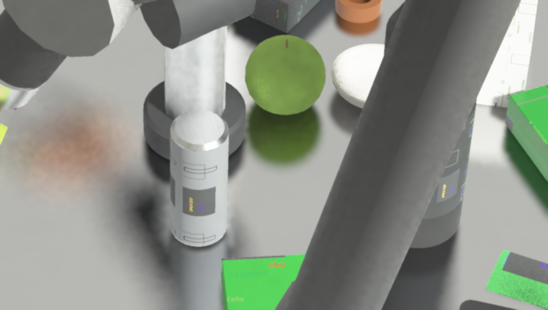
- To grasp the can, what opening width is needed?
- 0.05 meters
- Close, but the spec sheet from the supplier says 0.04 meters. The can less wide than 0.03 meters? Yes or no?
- No
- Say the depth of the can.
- 1.48 meters
